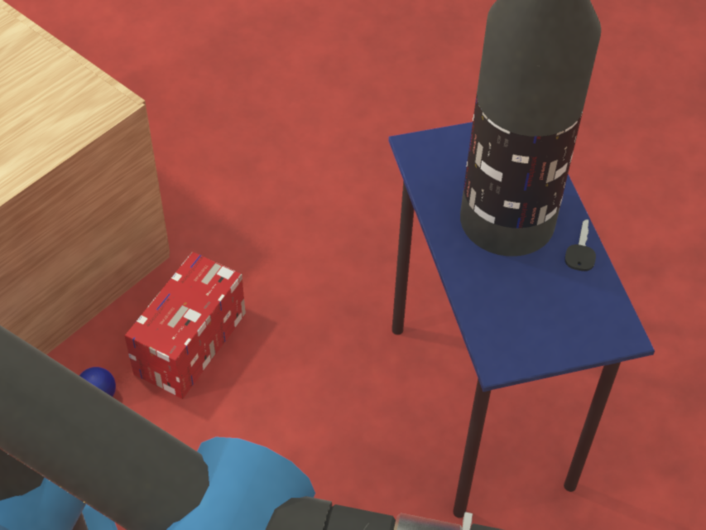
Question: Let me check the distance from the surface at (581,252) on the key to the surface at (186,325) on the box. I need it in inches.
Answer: 17.5 inches.

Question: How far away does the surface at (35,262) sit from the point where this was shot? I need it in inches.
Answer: 49.2 inches.

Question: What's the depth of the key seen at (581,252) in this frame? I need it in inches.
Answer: 42.5 inches.

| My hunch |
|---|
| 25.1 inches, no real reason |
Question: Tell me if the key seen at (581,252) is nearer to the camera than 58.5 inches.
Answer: Yep.

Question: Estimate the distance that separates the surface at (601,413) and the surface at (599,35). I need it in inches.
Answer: 15.4 inches.

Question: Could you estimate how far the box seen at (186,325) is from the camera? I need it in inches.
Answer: 50.9 inches.

